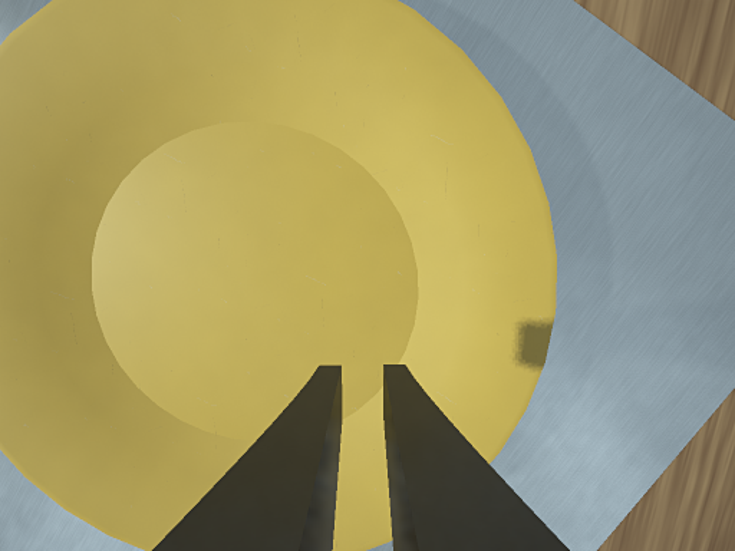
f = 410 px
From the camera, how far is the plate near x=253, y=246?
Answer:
Approximately 18.3 cm
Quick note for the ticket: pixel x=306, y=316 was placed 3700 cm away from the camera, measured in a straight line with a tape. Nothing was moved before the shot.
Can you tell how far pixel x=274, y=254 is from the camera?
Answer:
Approximately 18.4 cm
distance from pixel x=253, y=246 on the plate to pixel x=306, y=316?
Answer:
Approximately 4 cm
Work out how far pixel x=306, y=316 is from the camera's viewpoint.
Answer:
3700 cm can't be right. It looks like about 18.9 cm.
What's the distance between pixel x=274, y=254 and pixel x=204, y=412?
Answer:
Approximately 8.6 cm
